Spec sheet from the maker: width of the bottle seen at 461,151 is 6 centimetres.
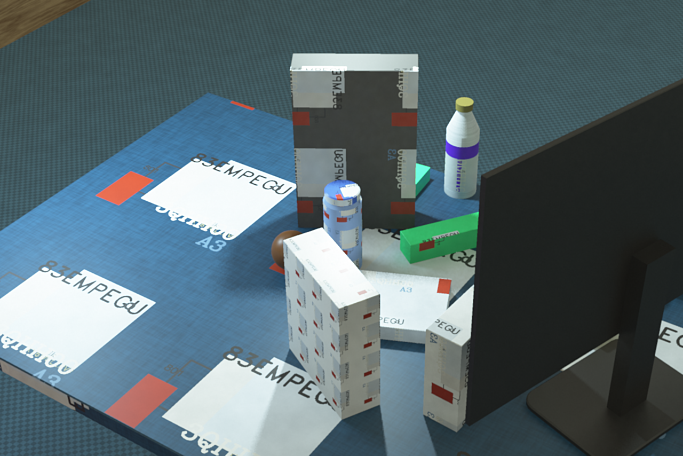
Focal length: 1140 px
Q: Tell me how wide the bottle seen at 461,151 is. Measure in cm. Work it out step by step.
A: Physical size: about 6.0 cm (your figure)
No estimate is needed, so the answer is 6.0 cm.
